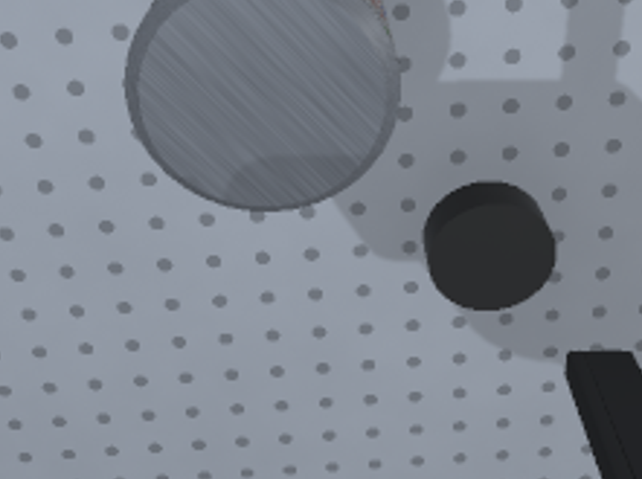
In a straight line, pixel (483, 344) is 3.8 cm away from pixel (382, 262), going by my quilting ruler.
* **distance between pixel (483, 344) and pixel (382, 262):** 3.8 cm
